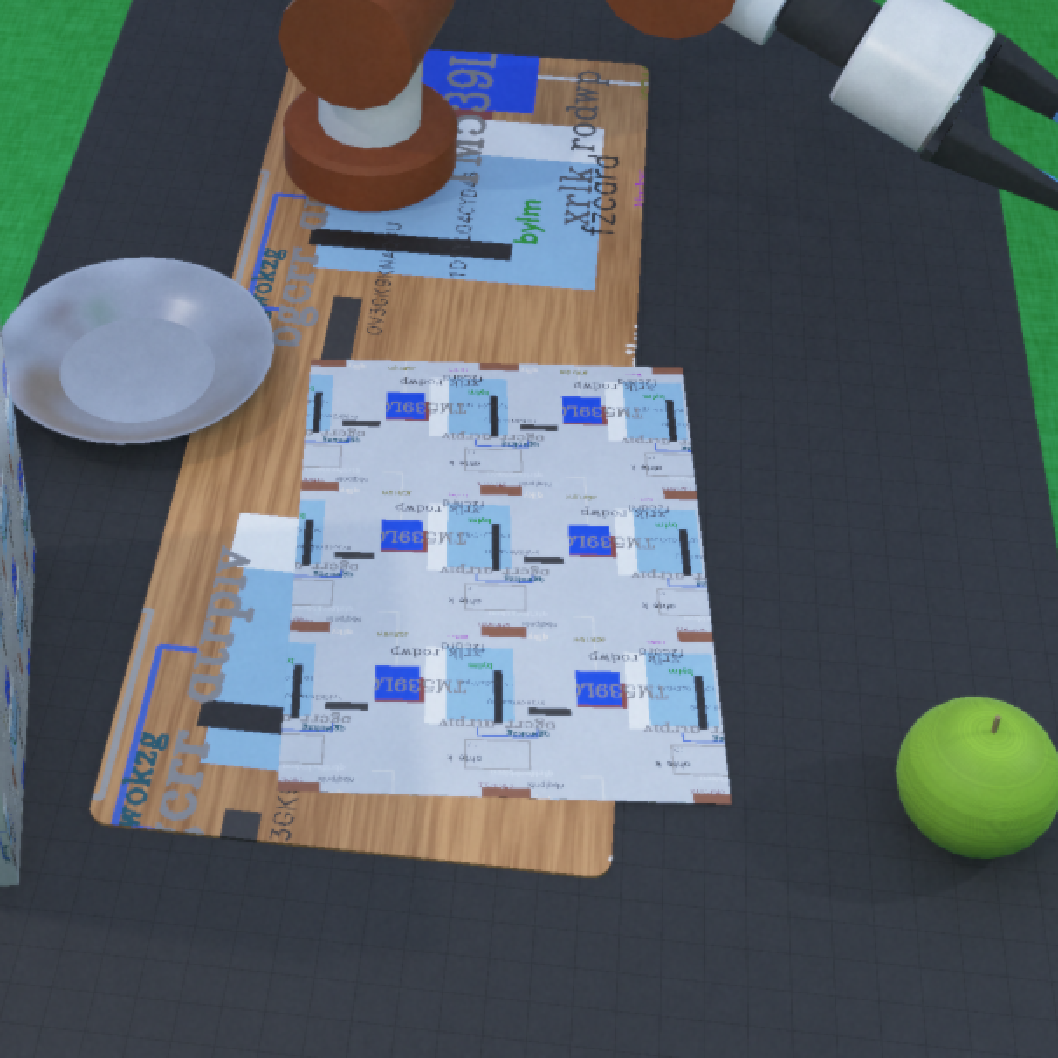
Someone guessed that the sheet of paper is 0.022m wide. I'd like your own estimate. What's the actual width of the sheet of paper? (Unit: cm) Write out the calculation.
Distance ≈ 107.1 cm
Edge pixels: (296, 574), (706, 586)
Span in the image = sqrt((706 - 296)^2 + (586 - 574)^2) = 410 px
Focal length ≈ 2100 px
True span = distance * span in the image / focal length = 107.1 * 410 / 2100 = 20.9 cm
